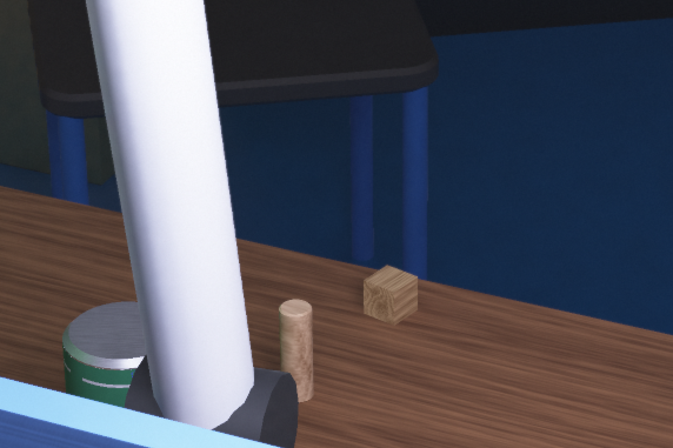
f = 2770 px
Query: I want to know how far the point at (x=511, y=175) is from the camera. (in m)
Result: 3.78 m
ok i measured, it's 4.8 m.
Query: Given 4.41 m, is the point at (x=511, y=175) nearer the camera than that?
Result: no
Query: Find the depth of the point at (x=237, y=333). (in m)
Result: 1.72 m
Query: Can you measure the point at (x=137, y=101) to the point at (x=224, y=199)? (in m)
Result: 0.1 m
